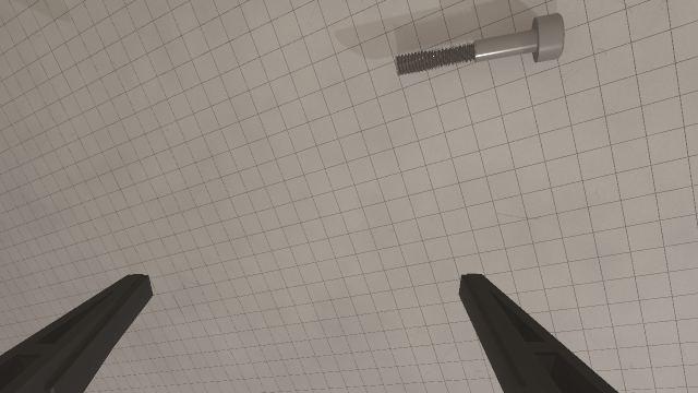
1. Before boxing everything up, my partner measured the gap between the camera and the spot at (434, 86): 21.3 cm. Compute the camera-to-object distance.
The depth is 21.3 cm.
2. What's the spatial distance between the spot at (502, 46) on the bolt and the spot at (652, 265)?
15.2 cm
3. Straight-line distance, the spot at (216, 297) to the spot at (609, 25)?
31.9 cm
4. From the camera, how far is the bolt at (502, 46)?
The depth is 18.4 cm.
